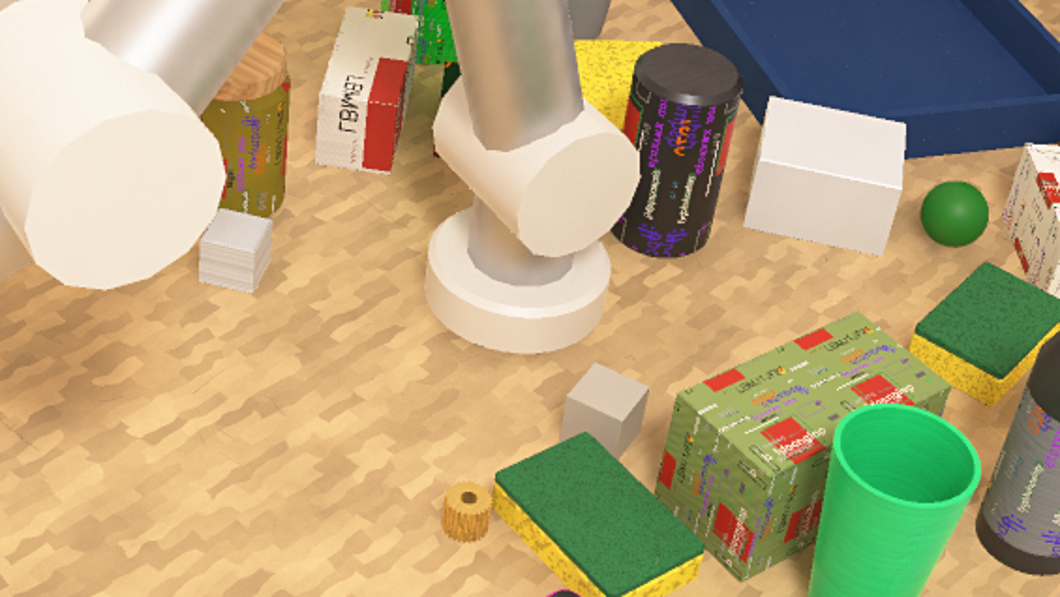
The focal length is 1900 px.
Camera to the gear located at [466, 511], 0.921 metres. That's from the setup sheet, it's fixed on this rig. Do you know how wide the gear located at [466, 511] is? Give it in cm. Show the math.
Distance from the camera = 92.1 cm, as given
Edges: (443, 508), (488, 514)
Span in the image = √((488 - 443)² + (514 - 508)²) = 45 px
Actual span = distance from the camera · span in the image / focal length = 92.1 · 45 / 1900 = 2.2 cm
